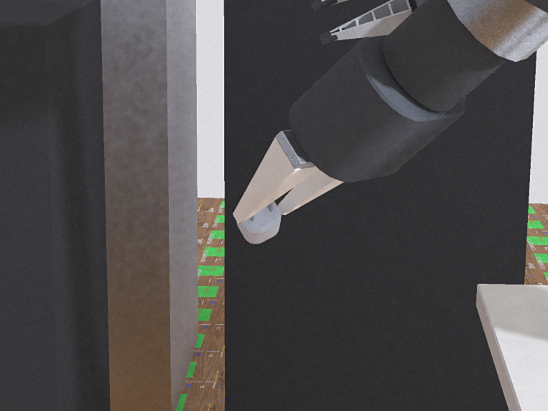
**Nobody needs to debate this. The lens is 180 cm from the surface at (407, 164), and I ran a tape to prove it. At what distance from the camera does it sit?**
180 cm.

